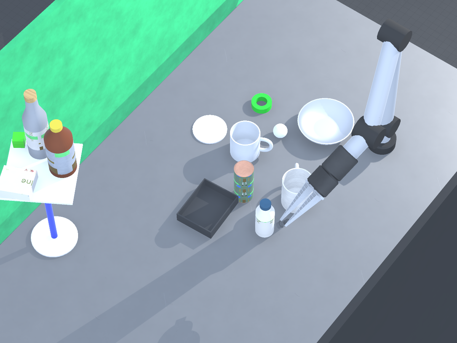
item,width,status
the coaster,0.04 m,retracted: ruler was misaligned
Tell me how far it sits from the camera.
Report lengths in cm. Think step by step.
Physical size ~ 9.5 cm
Edges: (192, 129), (227, 129)
Apparent size = 227 - 192 = 35 px
Focal length ~ 1440 px
Distance = focal length * physical size / apparent size = 1440 * 9.5 / 35 = 390.9 cm
